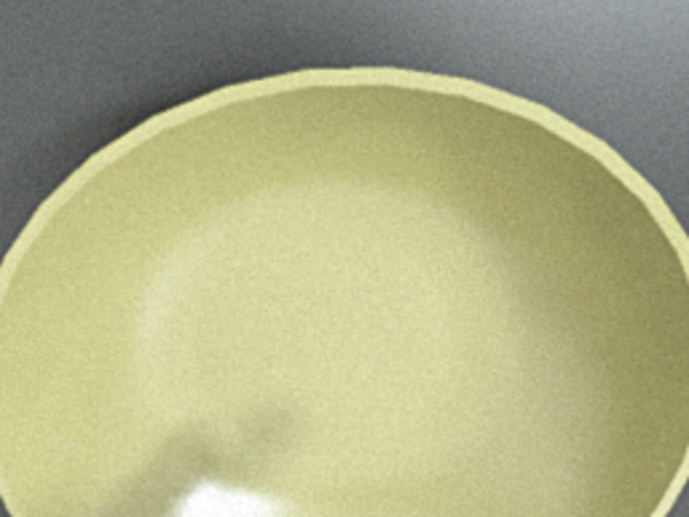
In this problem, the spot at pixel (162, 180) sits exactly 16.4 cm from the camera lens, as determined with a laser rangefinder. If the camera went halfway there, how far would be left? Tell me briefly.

That comes to 8.2 cm.

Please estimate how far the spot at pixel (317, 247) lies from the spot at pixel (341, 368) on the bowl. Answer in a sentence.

The straight-line distance between the spot at pixel (341, 368) on the bowl and the spot at pixel (317, 247) is 4 cm.

